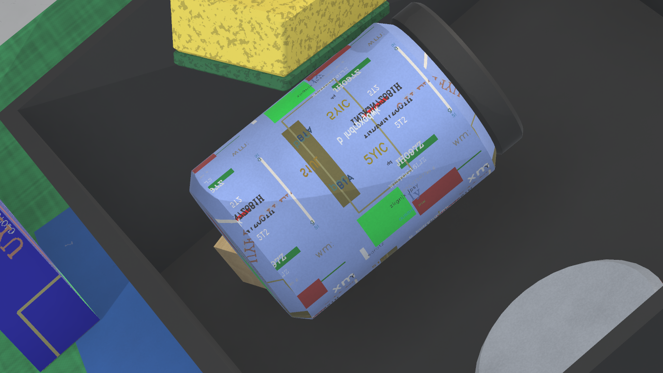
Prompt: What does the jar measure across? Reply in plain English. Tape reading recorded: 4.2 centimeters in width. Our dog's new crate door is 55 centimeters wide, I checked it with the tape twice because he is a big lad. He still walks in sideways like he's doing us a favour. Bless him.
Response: The jar has a width of 4.2 centimeters.

